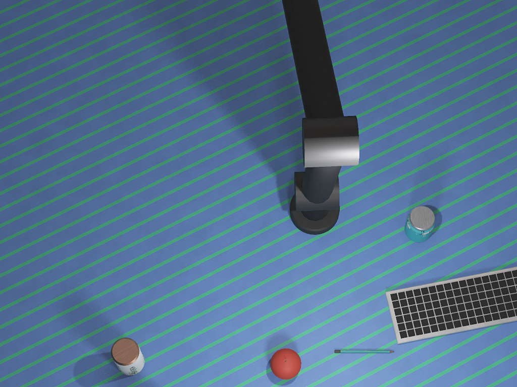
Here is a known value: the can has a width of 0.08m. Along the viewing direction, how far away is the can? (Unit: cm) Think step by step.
Real span ≈ 8.0 cm, as given
Endpoints: (115, 362), (140, 350)
Span in the image = √((140 − 115)² + (362 − 350)²) = 28 px
Focal length ≈ 1160 px
Depth = focal length × real span / span in the image = 1160 × 8.0 / 28 = 331.4 cm
